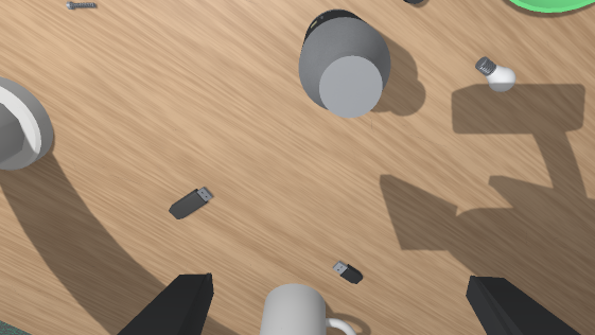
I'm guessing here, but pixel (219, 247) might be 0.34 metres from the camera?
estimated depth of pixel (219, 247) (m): 0.417
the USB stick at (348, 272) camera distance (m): 0.413
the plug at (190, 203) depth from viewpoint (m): 0.382
